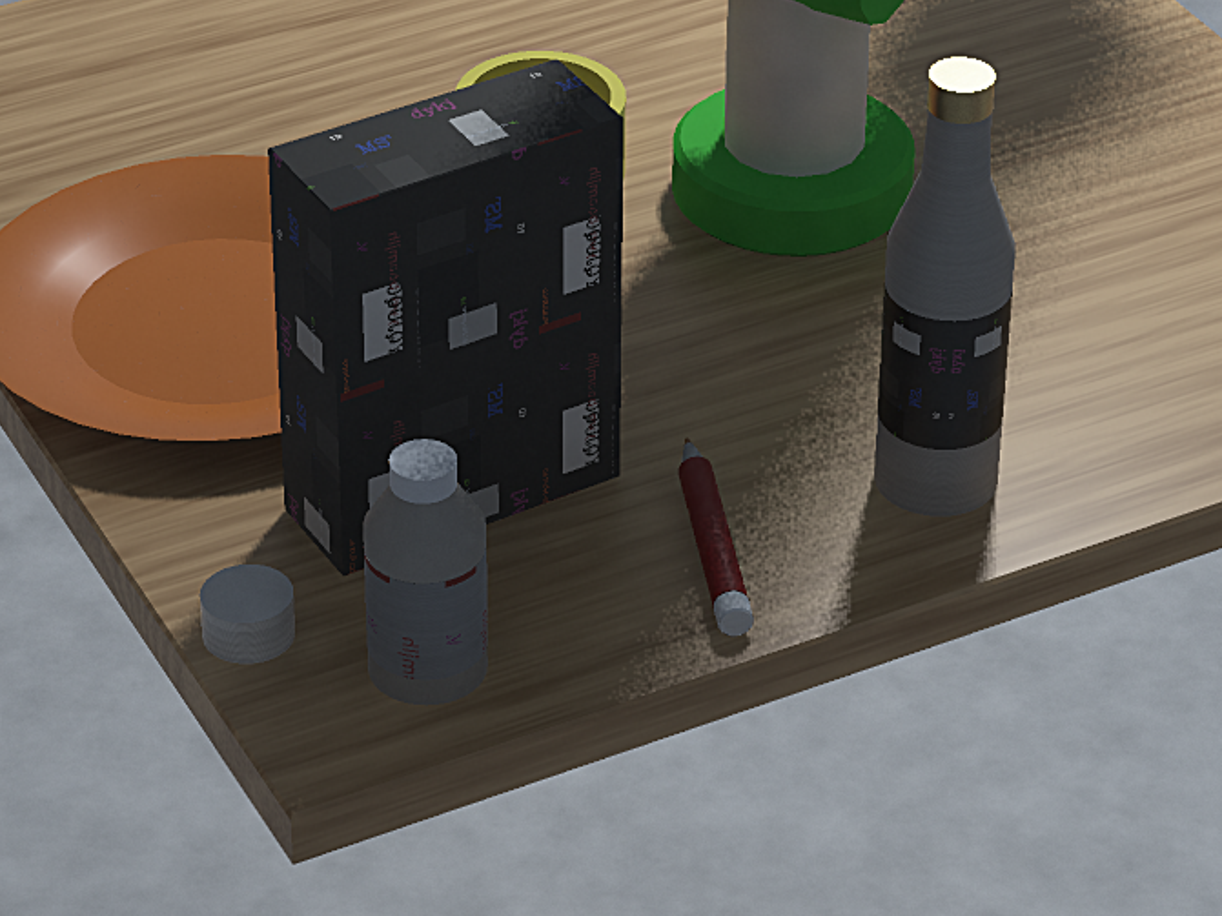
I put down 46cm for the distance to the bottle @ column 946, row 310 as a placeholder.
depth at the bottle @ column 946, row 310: 192cm
